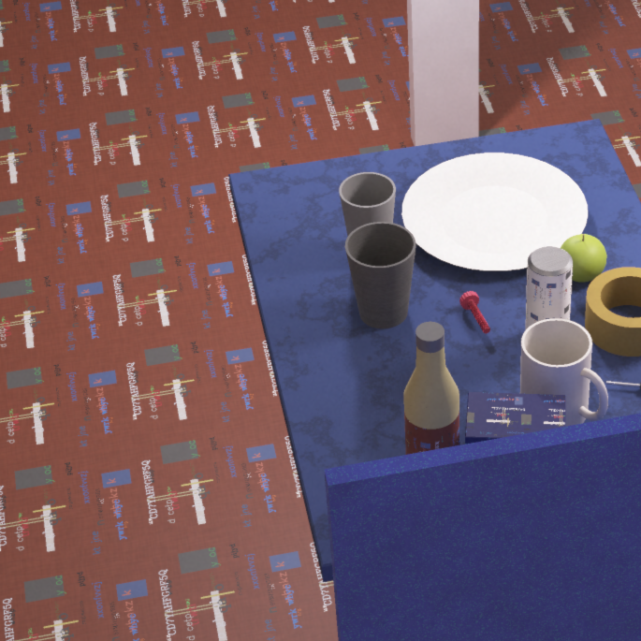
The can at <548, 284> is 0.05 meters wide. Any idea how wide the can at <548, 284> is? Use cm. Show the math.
Physical span ≈ 5.0 cm (given)
There's nothing to calculate: the width is 5.0 cm.
